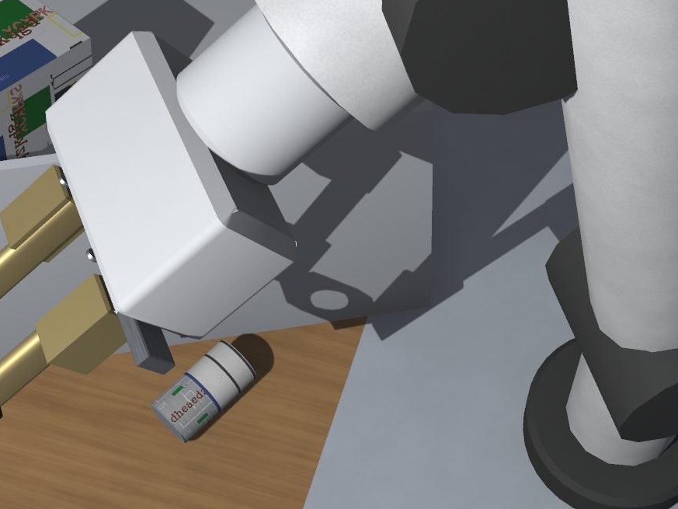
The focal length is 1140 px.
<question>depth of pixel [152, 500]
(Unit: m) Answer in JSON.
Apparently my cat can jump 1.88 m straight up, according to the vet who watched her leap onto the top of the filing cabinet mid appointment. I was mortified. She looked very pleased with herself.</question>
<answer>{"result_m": 0.713}</answer>
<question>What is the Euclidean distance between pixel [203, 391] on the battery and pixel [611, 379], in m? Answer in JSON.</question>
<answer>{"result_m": 0.275}</answer>
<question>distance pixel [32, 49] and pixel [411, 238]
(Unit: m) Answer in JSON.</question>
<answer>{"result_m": 0.26}</answer>
